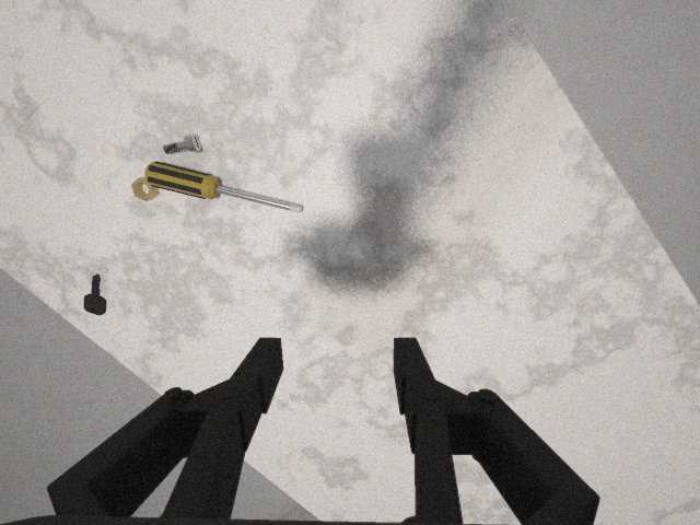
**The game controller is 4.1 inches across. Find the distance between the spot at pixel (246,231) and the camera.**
13 inches

